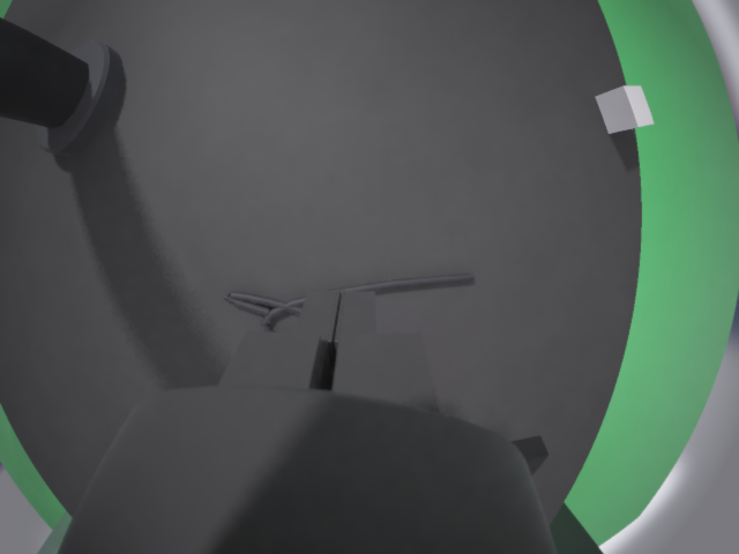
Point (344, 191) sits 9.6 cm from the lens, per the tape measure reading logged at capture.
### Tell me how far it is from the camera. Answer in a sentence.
The range from the camera to point (344, 191) is 9.6 cm.

